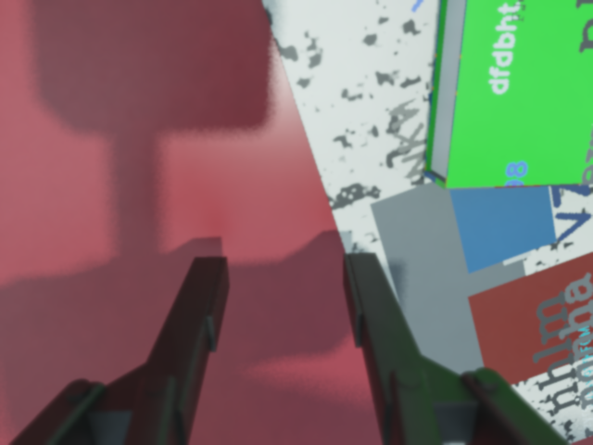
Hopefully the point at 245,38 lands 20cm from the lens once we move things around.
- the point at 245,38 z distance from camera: 15cm
